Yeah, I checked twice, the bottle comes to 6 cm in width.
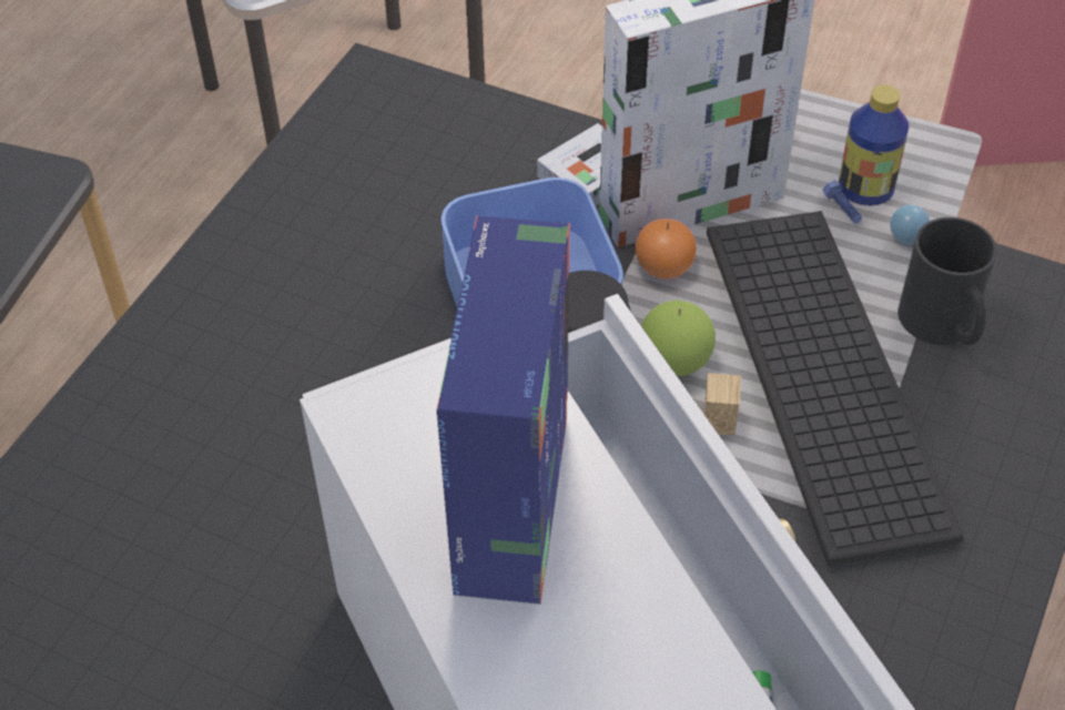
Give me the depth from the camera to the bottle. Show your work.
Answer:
Real span: about 6.0 cm (your figure)
Opposite edges: (847, 139), (903, 151)
Span in the image = sqrt((903 - 847)^2 + (151 - 139)^2) = 57 px
Focal length: about 1590 px
Depth = focal length * real span / span in the image = 1590 * 6.0 / 57 = 167.4 cm
